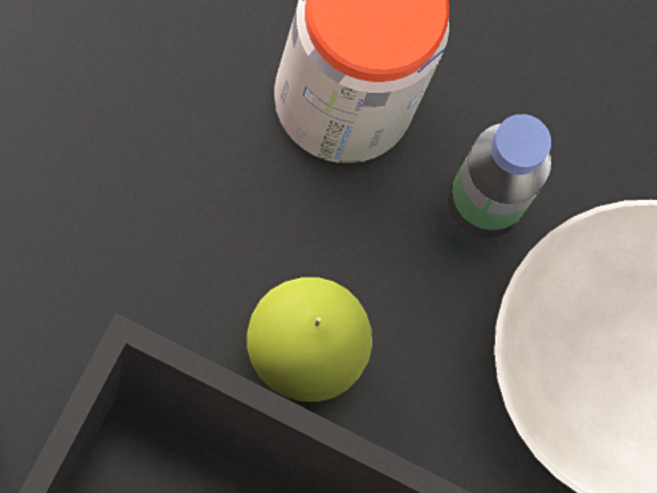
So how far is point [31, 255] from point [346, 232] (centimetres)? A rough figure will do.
18 cm.
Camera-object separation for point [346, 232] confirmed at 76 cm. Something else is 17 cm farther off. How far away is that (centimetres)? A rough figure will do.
93 cm.
